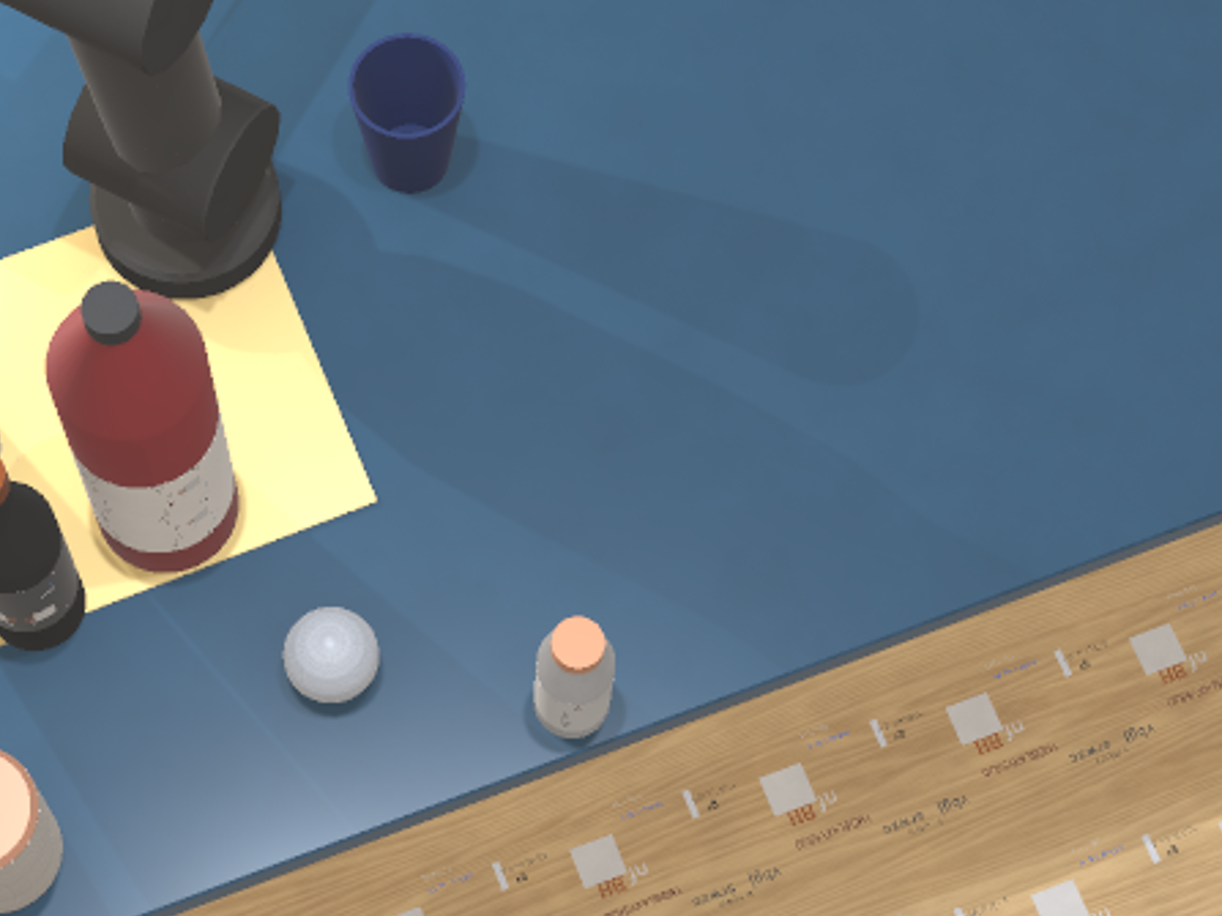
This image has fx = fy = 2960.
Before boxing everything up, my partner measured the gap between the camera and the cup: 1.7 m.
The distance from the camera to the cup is 1.7 m.
